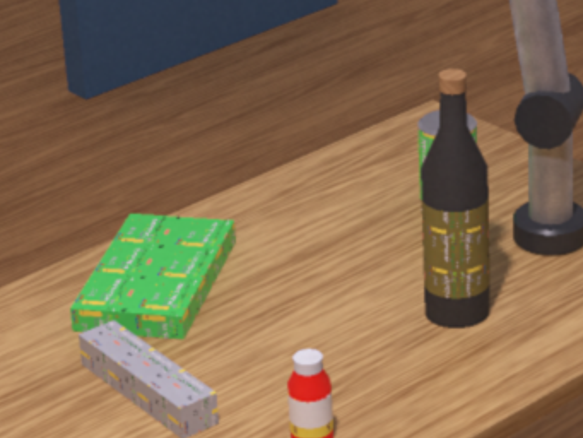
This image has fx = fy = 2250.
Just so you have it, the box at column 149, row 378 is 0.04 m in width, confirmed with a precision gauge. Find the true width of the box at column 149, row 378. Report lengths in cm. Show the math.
Physical size ≈ 4.0 cm (given)
So the width is 4.0 cm.
